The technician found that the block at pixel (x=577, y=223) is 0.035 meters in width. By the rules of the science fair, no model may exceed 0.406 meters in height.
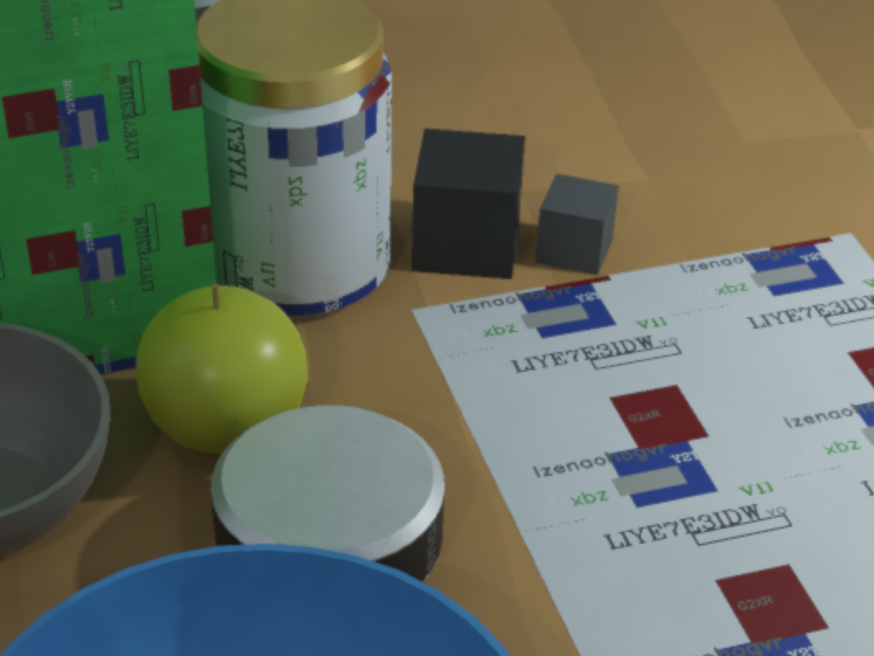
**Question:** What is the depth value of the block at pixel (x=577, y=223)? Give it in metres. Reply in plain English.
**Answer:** Measured from the camera, the block at pixel (x=577, y=223) is 0.826 m away.

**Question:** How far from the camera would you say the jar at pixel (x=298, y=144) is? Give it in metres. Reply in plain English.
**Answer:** Along the camera's viewing axis, the jar at pixel (x=298, y=144) is 0.743 m out.

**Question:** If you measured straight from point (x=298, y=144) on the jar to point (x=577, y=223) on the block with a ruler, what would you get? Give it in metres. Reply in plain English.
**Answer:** The Euclidean distance from point (x=298, y=144) on the jar to point (x=577, y=223) on the block measures 0.152 m.

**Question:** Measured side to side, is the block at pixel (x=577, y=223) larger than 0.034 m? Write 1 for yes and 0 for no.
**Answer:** 1

